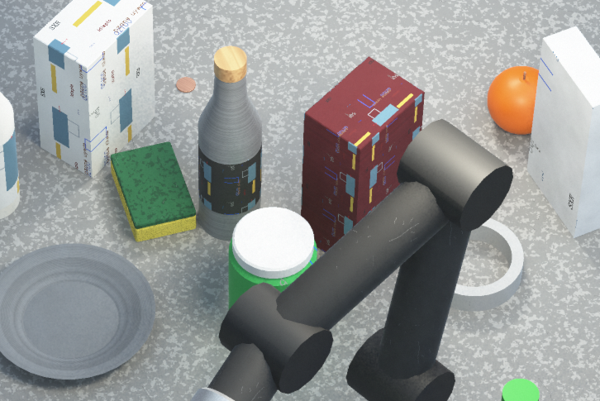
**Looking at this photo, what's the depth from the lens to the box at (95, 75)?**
295 cm.

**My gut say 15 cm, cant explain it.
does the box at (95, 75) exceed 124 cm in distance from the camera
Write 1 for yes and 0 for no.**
1

